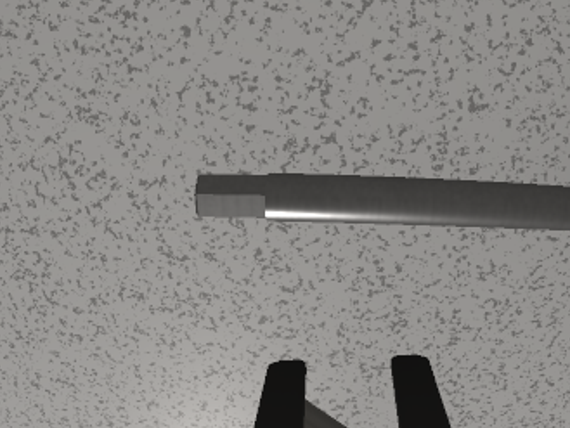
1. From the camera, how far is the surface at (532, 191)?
approximately 76 millimeters
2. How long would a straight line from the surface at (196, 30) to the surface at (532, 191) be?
approximately 55 millimeters
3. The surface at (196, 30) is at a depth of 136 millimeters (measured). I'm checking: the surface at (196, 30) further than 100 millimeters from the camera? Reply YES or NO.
YES
